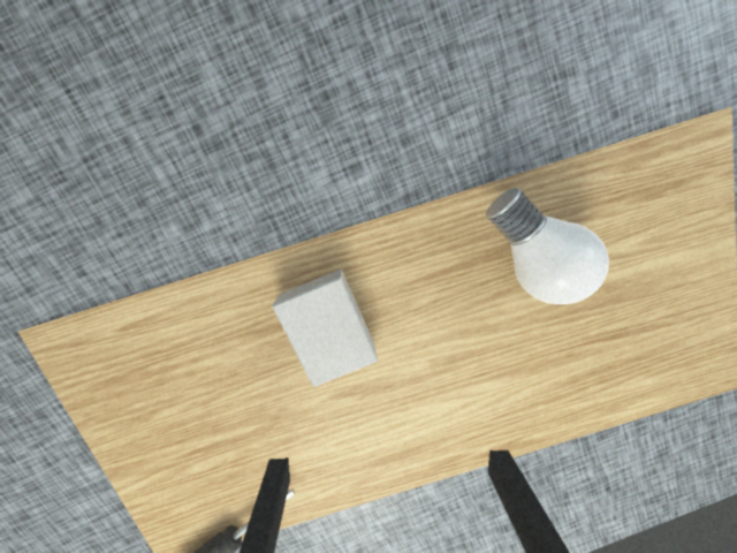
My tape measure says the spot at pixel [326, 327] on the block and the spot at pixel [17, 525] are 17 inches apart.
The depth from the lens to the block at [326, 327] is 12 inches.
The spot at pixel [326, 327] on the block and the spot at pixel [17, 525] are 17 inches apart.
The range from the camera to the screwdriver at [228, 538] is 15 inches.
